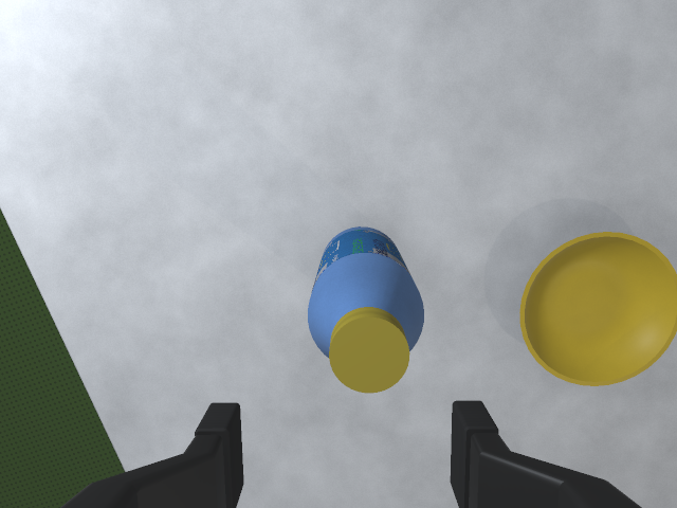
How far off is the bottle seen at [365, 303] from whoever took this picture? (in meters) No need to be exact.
0.21 meters
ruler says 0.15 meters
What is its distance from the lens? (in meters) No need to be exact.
0.15 meters
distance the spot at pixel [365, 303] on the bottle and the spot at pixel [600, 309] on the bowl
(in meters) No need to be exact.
0.15 meters
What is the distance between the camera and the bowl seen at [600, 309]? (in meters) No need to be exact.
0.25 meters
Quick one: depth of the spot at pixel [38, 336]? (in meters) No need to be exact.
0.88 meters
